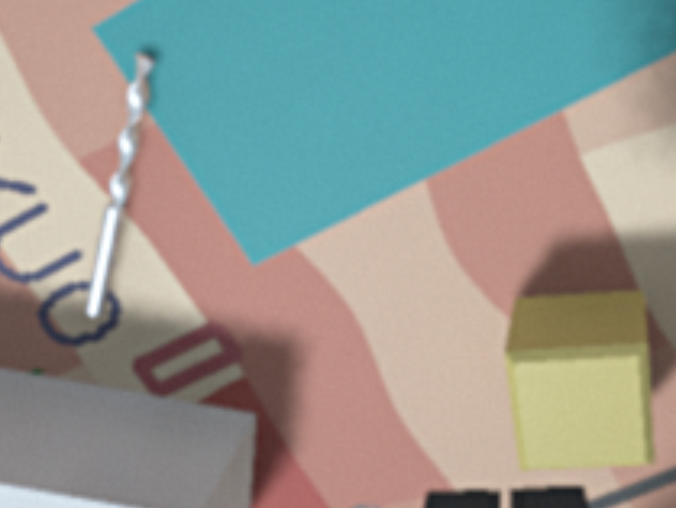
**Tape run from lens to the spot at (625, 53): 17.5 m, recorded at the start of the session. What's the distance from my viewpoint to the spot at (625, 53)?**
It looks closer to 17.5 centimeters, so I'd double-check that 17.5 m.

